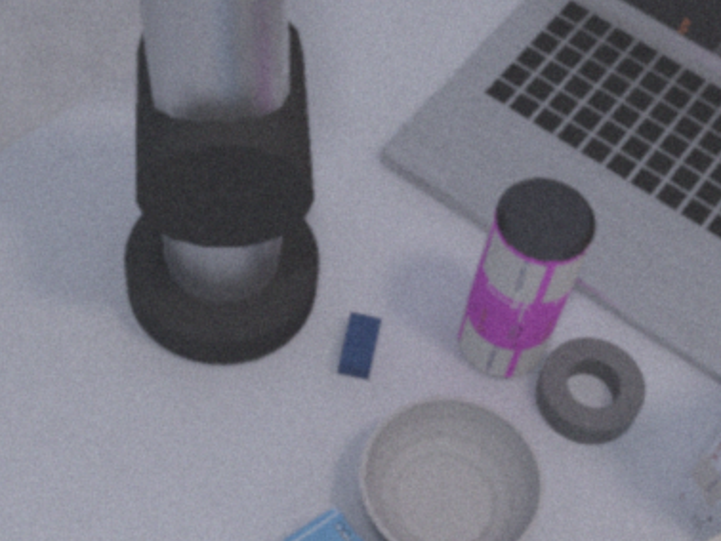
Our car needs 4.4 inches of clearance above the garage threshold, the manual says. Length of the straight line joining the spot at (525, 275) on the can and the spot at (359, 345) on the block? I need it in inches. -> 5 inches
